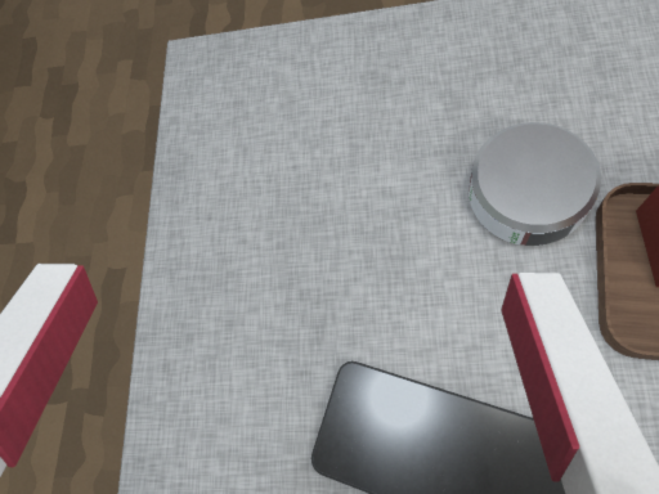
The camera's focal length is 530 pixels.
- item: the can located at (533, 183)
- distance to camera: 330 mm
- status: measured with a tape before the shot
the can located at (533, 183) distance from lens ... 330 mm
